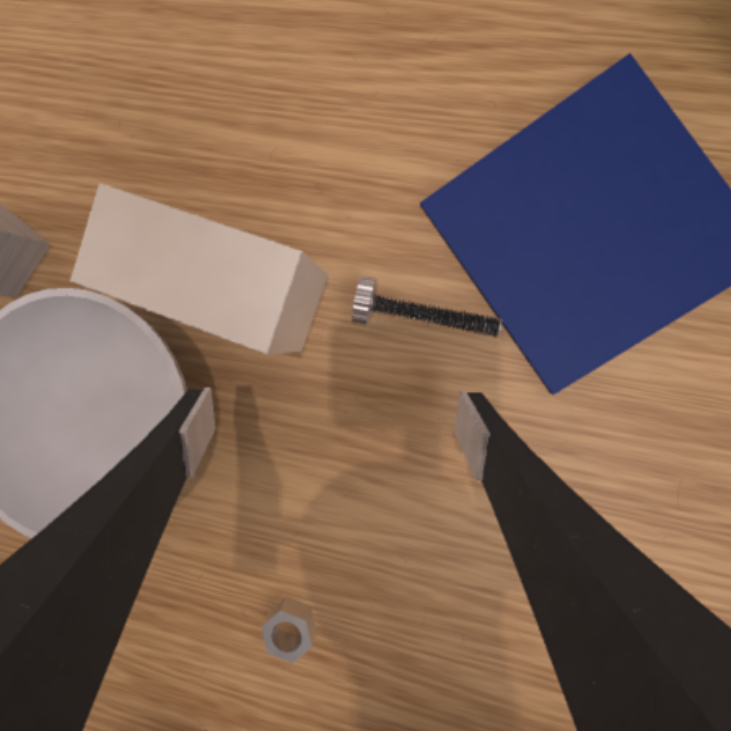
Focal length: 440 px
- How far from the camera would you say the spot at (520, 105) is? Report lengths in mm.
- Its depth is about 171 mm.
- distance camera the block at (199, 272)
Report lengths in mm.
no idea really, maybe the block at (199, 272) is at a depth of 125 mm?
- 136 mm, roughly.
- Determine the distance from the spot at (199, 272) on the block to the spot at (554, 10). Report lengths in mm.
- About 166 mm, straight-line.
